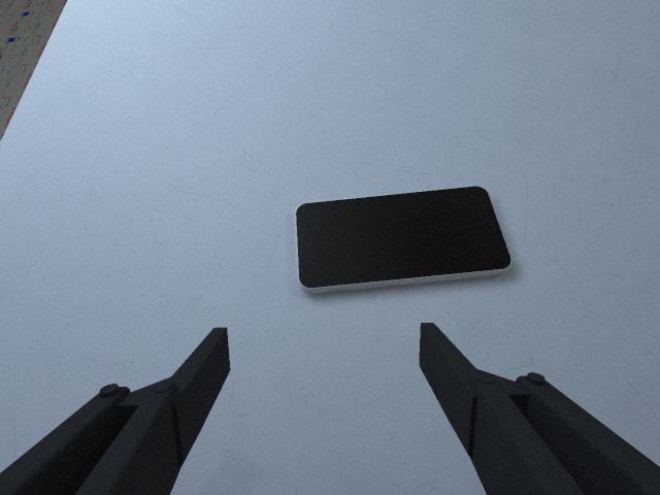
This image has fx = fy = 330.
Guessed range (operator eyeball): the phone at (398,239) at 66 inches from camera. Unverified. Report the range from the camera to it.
around 9.8 inches
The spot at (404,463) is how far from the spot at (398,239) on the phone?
around 5.7 inches
